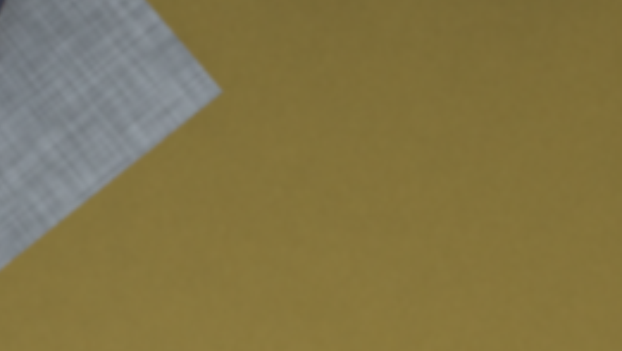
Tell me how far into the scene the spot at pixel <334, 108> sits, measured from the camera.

Close to 23.8 cm.

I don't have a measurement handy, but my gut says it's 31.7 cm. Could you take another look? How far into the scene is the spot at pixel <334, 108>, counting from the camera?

Looks like 23.8 cm.

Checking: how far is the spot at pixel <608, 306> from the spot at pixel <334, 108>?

9.1 cm

